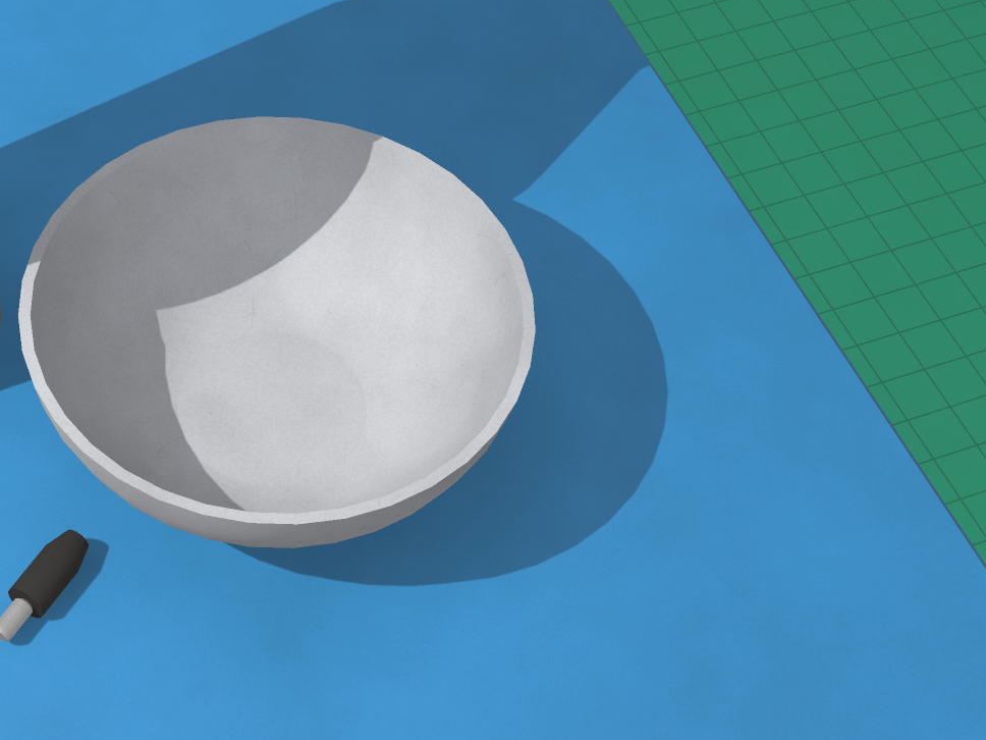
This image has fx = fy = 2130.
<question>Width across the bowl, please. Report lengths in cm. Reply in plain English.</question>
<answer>Roughly 12.9 centimetres.</answer>
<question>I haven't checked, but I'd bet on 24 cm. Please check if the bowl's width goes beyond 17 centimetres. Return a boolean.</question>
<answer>false</answer>
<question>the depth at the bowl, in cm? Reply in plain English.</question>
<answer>I'd say 59.2 centimetres.</answer>
